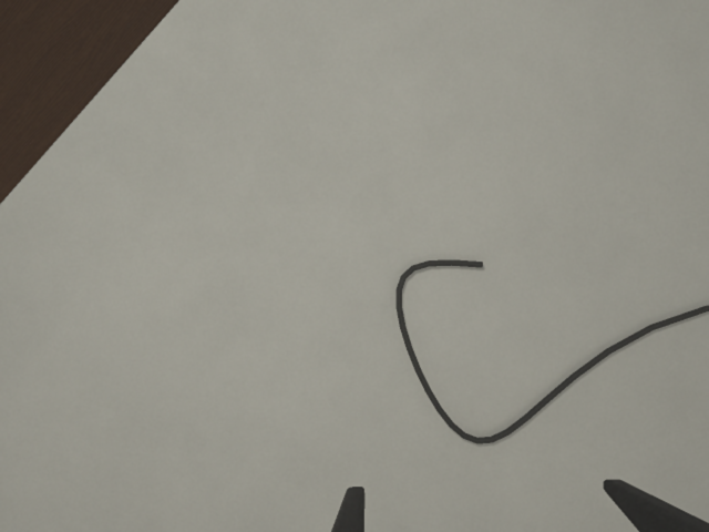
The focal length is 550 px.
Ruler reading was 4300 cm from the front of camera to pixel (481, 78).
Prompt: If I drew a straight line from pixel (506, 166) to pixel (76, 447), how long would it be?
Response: 37.3 cm

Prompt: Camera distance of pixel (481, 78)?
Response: That 4300 cm doesn't fit this picture. I'd estimate 41.6 cm.

